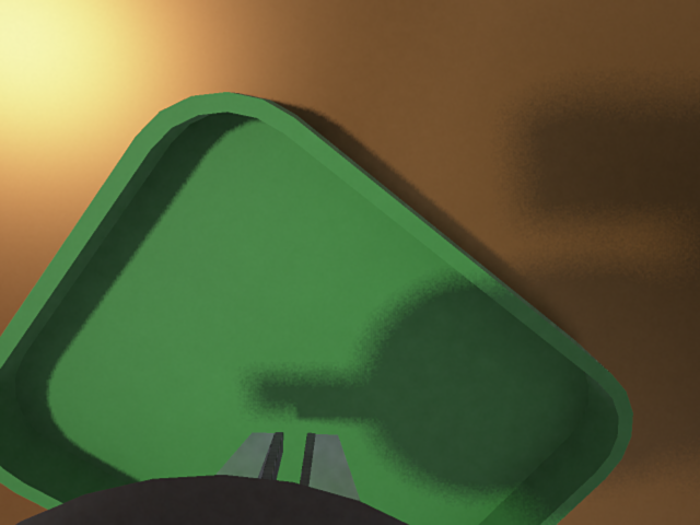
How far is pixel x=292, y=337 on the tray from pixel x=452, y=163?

Estimated: 0.068 meters.

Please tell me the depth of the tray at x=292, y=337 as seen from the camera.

The depth is 0.152 meters.

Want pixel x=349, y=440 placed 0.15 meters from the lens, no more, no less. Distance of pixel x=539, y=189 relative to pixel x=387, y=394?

Roughly 0.077 meters.

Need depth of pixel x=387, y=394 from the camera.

Maybe 0.16 meters.

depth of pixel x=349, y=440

I'd say 0.164 meters.

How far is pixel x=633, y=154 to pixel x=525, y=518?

Looks like 0.117 meters.

